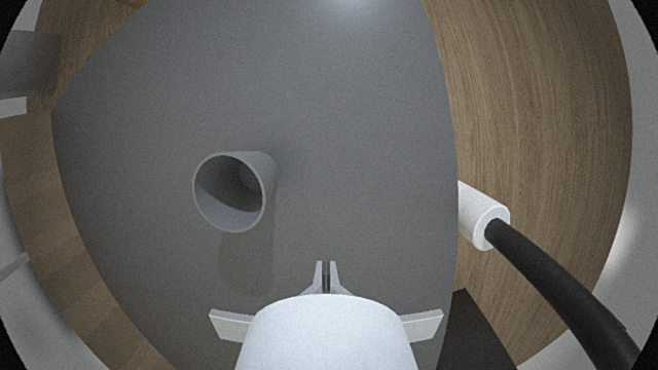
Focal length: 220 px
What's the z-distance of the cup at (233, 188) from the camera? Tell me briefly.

About 28 centimeters.

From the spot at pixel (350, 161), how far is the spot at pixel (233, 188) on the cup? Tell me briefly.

Around 16 centimeters, point to point.

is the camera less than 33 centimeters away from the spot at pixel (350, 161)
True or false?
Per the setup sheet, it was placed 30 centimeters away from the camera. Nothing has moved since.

True

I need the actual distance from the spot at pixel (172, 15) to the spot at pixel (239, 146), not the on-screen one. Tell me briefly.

It comes to 28 centimeters.

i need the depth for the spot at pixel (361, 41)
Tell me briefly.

Depth: 25 centimeters.

